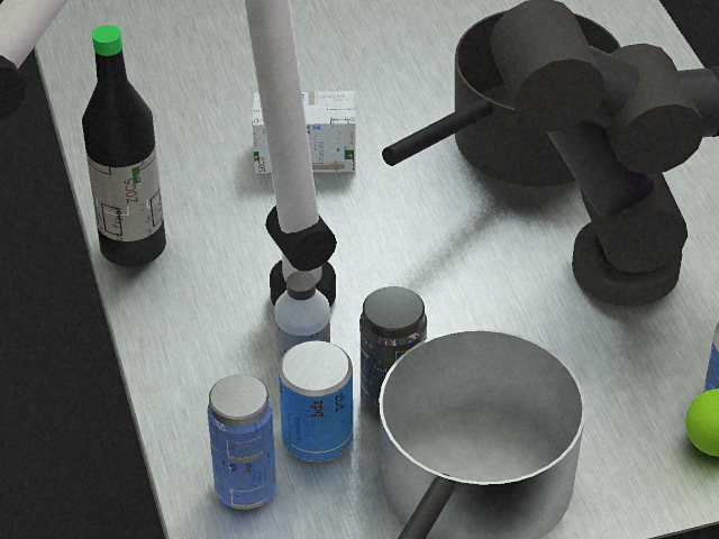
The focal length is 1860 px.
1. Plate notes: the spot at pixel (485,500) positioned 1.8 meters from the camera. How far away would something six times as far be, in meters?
10.8
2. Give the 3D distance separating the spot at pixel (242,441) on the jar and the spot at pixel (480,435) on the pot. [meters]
0.28
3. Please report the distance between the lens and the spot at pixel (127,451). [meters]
3.06
